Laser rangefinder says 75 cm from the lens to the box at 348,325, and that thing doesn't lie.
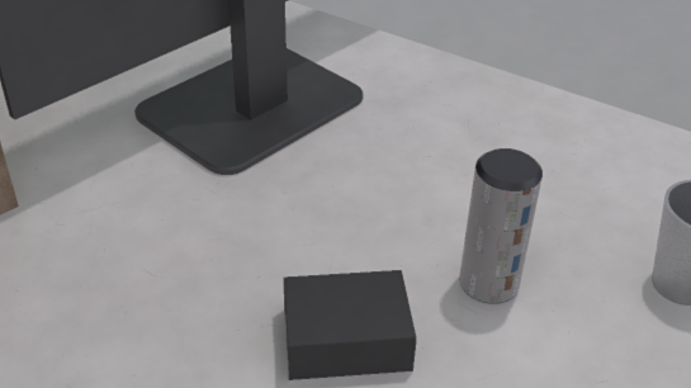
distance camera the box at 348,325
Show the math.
Depth ≈ 75.0 cm, as given
No estimate is needed, so the answer is 75.0 cm.
